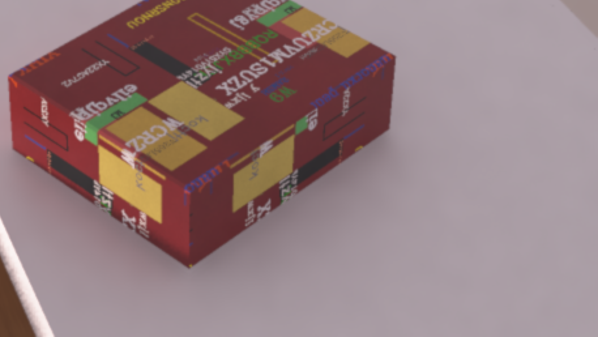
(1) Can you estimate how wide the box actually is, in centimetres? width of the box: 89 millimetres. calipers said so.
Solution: 8.9 cm
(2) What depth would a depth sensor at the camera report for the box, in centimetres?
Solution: 48.3 cm
